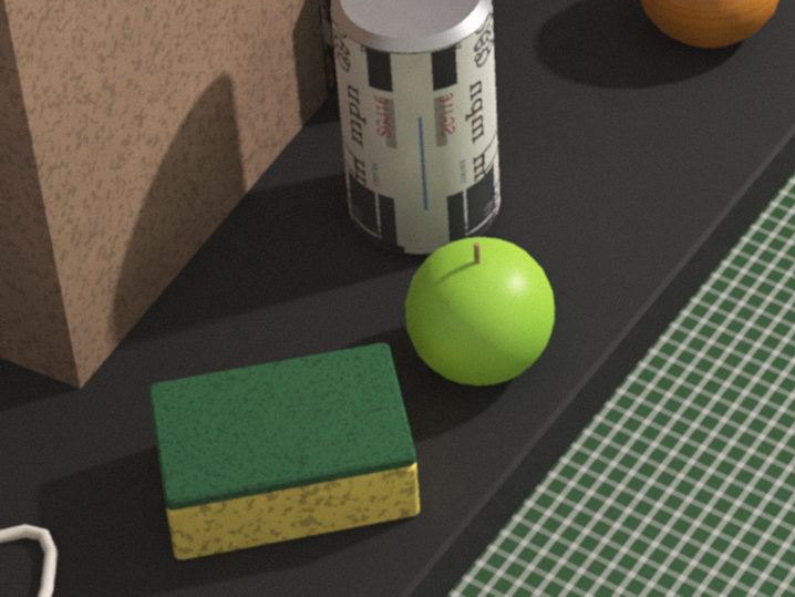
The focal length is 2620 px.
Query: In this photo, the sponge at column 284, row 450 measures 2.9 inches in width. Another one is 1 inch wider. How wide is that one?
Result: 3.9 inches
